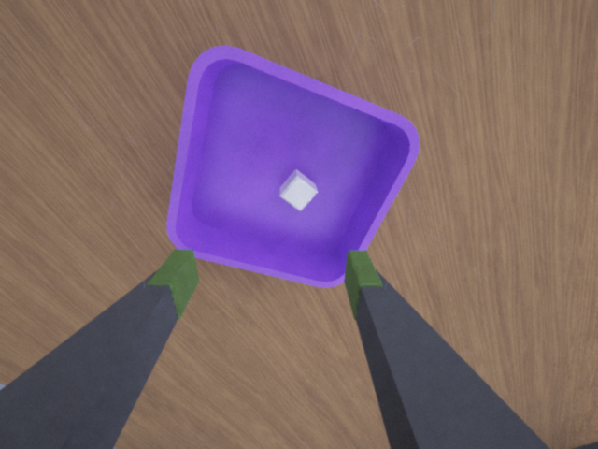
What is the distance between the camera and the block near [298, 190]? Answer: 17.9 centimetres.
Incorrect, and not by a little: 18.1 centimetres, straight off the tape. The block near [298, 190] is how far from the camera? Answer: 18.1 centimetres.
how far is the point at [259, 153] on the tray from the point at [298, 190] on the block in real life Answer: 3.9 centimetres.
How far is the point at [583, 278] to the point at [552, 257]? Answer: 5.3 centimetres.
